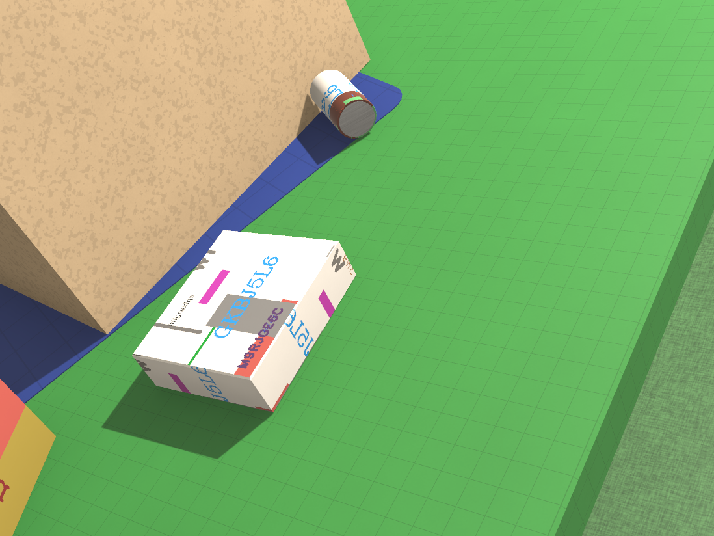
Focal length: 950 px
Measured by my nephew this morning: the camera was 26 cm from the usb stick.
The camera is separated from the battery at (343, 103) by 58 cm.
